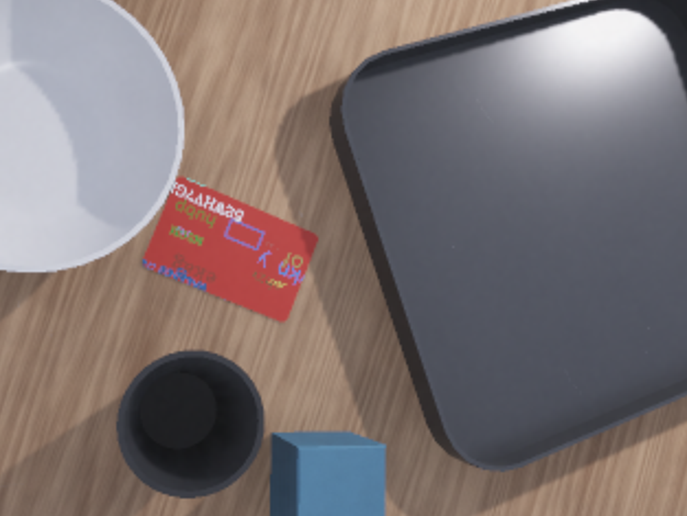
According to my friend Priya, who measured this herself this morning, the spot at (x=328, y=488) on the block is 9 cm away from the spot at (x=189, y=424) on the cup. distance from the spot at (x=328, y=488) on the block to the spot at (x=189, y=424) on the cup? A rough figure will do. 9 cm
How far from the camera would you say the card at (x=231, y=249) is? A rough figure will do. That's 46 cm.
